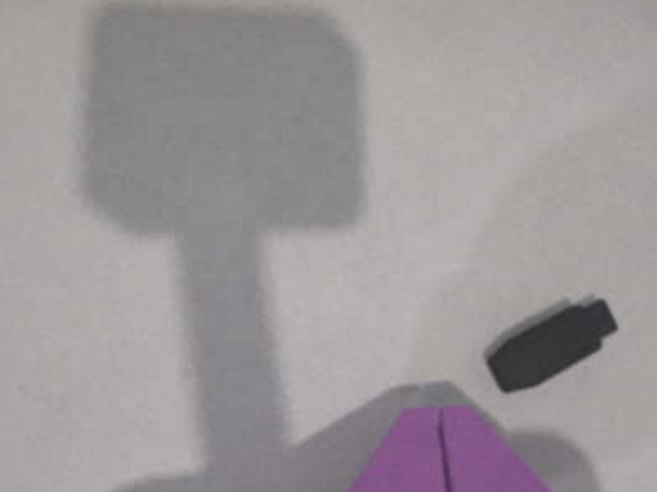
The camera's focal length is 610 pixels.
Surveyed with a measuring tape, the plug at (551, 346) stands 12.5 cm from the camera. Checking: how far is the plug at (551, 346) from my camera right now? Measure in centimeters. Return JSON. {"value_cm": 12.5}
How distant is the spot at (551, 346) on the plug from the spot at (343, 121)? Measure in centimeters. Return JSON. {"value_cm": 6.7}
